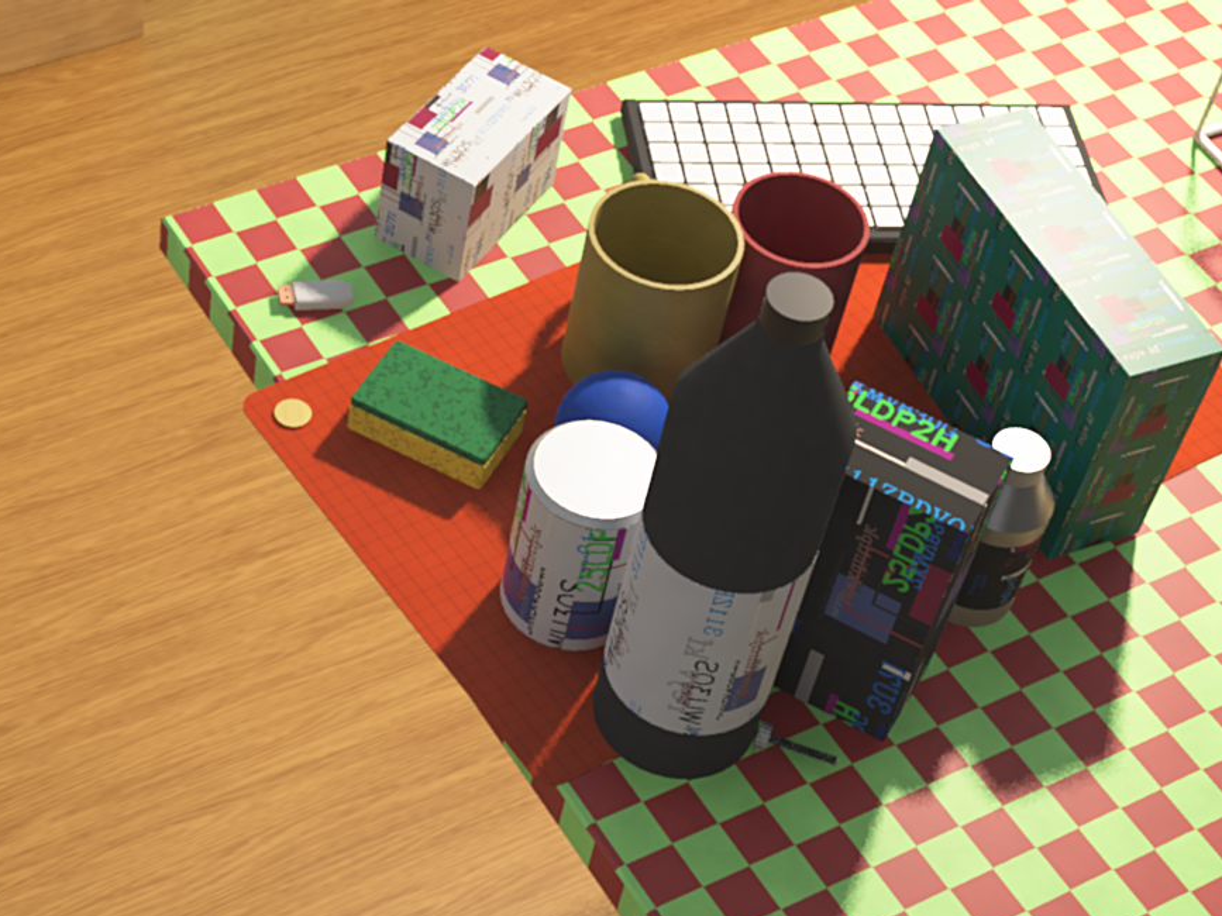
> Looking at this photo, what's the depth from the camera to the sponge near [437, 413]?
1.5 m
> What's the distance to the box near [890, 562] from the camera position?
1.33 m
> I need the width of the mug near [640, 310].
0.09 m
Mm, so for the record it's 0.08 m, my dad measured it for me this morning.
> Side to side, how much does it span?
0.08 m
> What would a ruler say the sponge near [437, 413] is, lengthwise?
0.09 m
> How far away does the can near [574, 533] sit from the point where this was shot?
1.28 m
